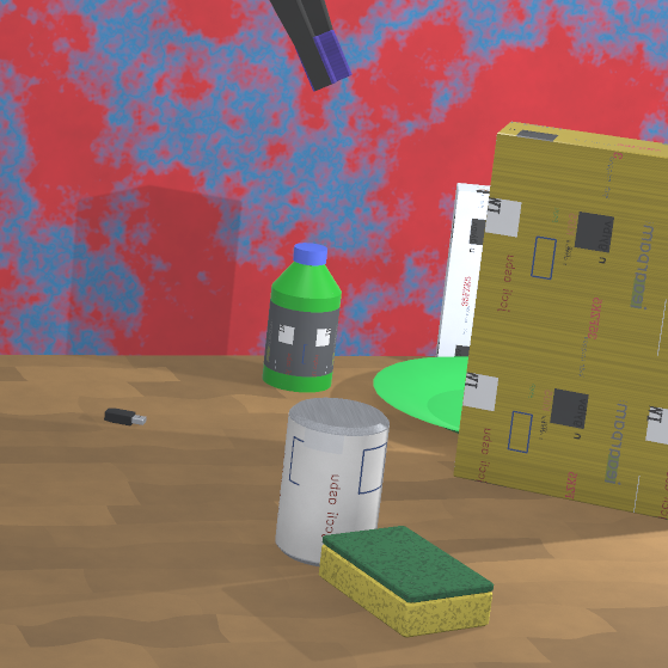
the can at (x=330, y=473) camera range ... 1.68 m
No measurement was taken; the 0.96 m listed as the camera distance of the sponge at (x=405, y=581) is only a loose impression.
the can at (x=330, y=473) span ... 0.1 m
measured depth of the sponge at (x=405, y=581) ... 1.6 m
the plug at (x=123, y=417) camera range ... 1.97 m
